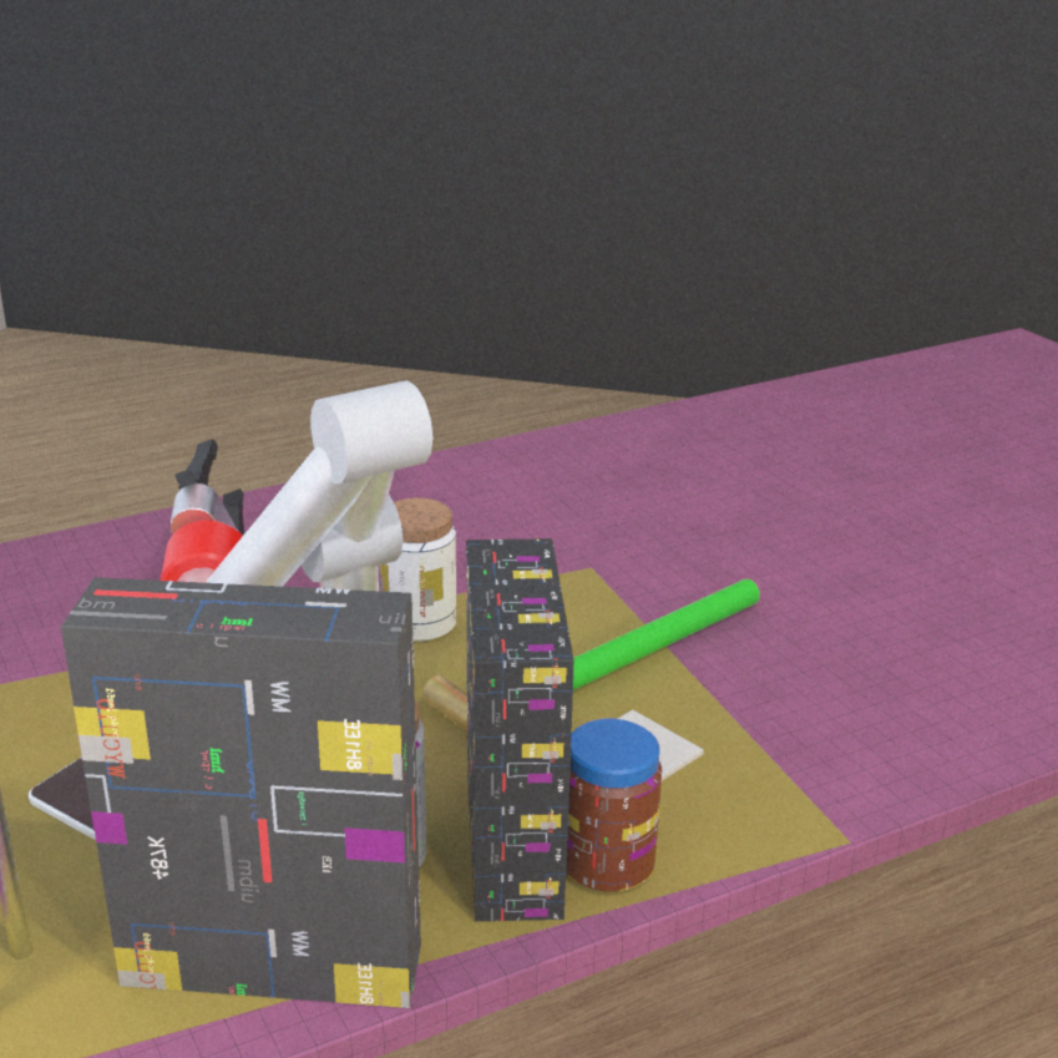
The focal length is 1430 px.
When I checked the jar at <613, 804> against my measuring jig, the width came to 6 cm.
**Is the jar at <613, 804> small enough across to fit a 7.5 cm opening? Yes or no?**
yes

